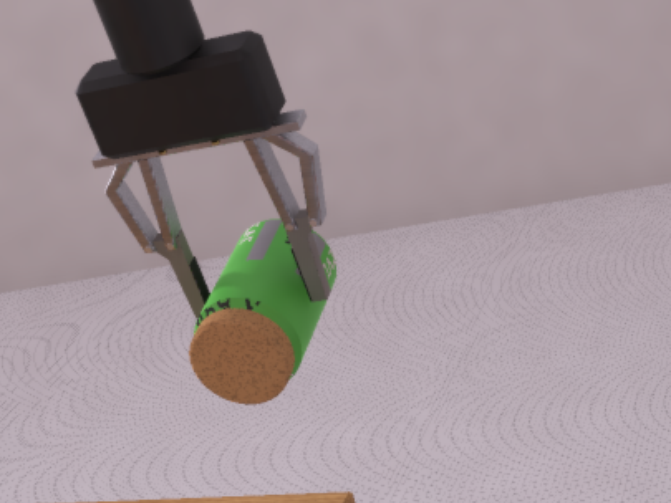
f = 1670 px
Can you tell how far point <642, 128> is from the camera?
451 cm.
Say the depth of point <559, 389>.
345.8 cm.
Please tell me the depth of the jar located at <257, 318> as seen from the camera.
96.3 cm.
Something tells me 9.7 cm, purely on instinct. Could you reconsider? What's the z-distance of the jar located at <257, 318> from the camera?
96.3 cm.
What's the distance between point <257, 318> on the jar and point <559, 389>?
255.6 cm.
